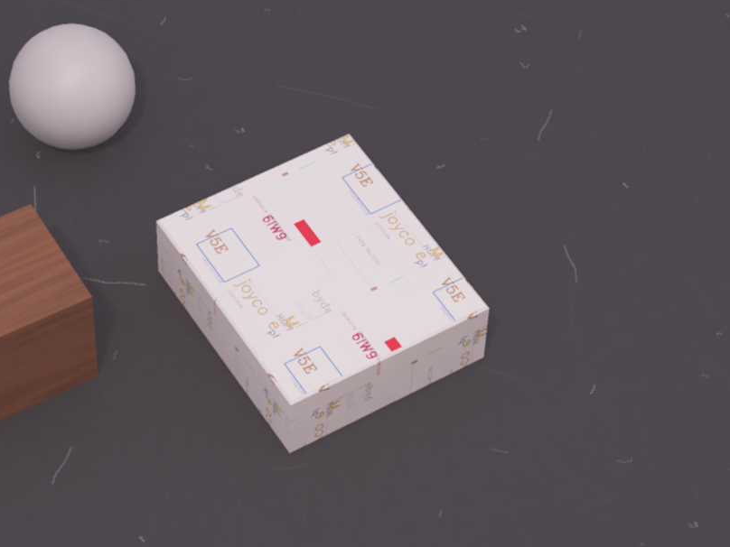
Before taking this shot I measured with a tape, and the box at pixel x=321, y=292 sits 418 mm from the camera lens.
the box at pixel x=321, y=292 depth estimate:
418 mm
